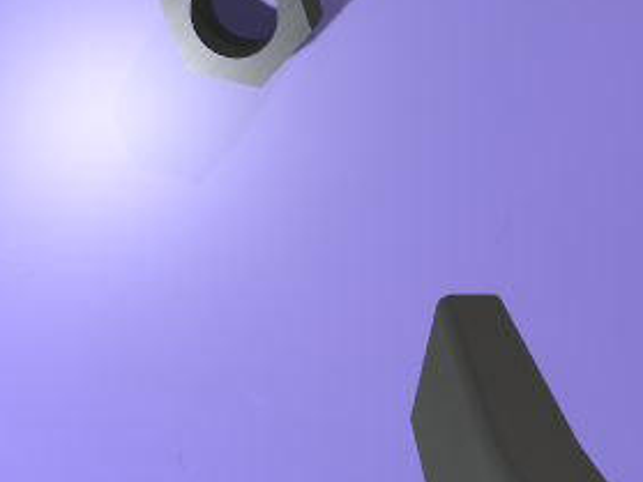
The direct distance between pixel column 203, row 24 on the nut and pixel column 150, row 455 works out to 0.154 m.
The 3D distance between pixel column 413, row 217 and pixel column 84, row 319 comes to 0.11 m.
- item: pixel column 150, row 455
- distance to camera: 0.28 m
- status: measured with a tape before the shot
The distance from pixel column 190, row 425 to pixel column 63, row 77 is 0.12 m.
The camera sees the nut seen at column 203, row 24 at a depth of 0.193 m.
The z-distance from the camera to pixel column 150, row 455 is 0.28 m.
